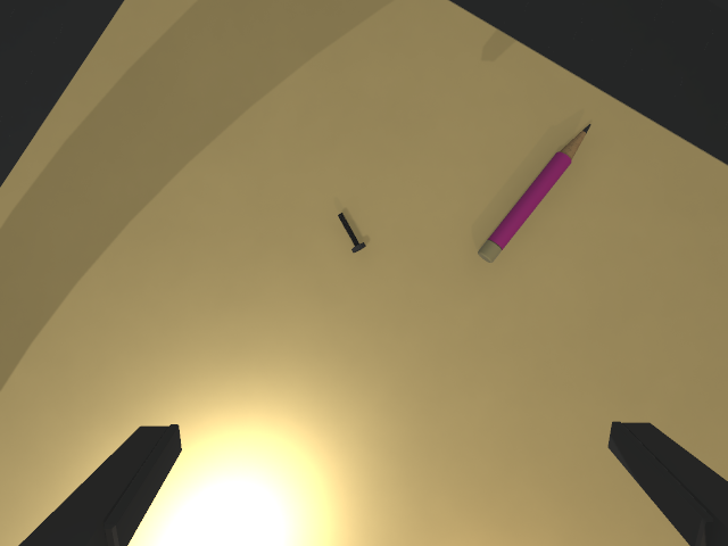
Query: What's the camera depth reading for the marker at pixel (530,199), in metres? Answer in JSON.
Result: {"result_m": 0.365}
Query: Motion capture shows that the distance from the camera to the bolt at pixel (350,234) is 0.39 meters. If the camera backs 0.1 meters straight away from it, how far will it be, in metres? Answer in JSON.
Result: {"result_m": 0.49}
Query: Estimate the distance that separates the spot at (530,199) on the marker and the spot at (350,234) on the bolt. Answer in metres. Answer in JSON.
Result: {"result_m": 0.151}
